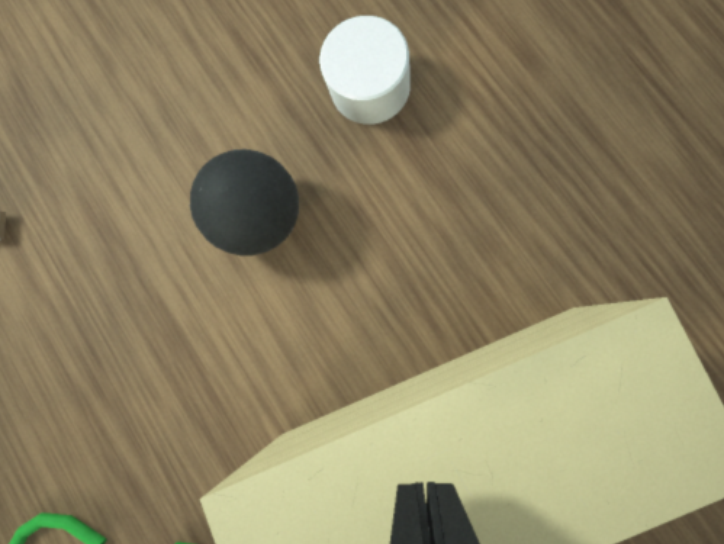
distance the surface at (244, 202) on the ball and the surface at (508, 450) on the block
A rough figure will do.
0.11 metres
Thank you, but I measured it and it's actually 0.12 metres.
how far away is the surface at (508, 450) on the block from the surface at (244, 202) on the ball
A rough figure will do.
0.12 metres
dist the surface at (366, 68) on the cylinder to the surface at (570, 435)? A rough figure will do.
0.15 metres
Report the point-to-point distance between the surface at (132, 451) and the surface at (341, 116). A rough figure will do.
0.17 metres
